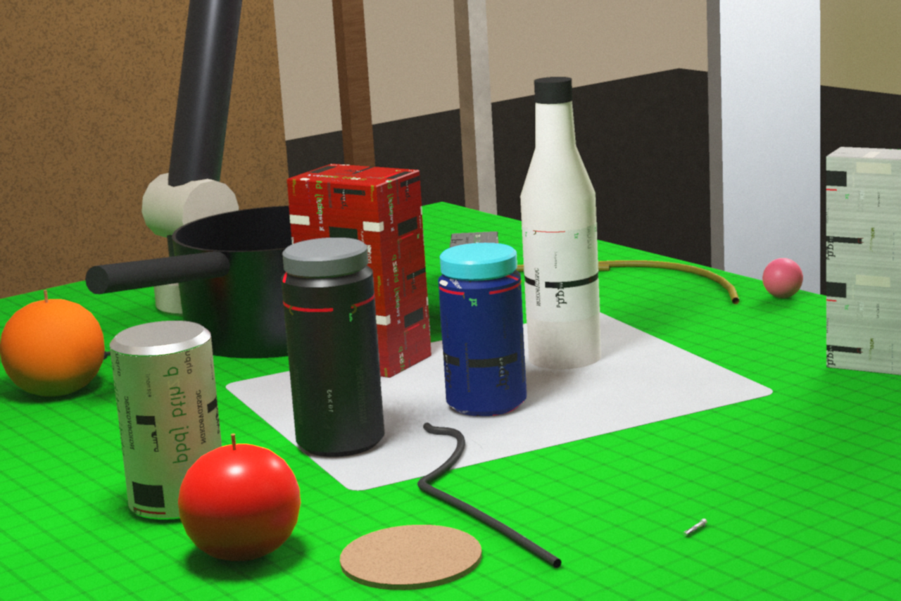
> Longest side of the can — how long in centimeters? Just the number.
13
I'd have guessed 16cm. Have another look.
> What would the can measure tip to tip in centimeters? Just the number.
13
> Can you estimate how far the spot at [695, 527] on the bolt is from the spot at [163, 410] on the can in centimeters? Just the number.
35
